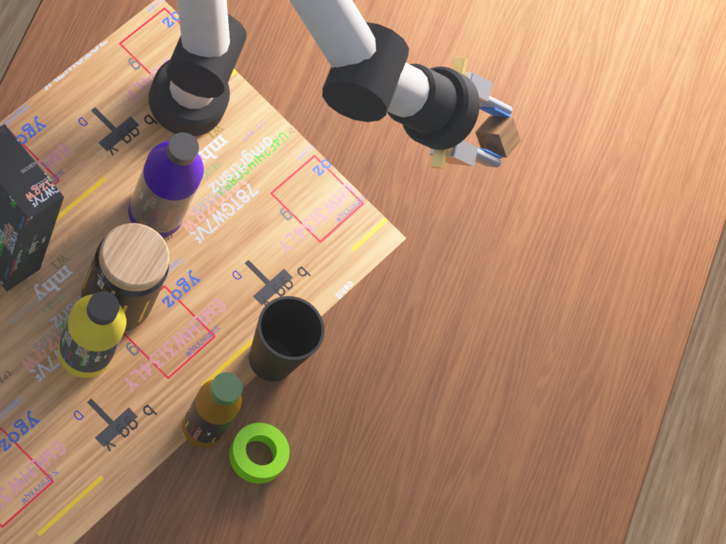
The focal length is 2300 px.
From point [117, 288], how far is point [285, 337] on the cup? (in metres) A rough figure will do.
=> 0.2
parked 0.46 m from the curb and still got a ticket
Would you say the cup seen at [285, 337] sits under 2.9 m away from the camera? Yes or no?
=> yes
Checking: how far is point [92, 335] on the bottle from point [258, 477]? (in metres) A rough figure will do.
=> 0.2
